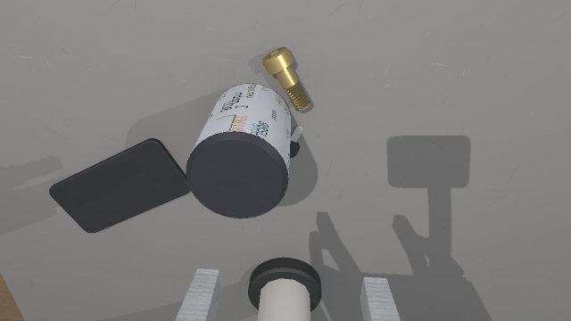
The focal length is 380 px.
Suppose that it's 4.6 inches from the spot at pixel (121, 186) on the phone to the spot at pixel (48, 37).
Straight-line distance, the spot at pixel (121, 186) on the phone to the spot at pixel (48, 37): 4.6 inches.
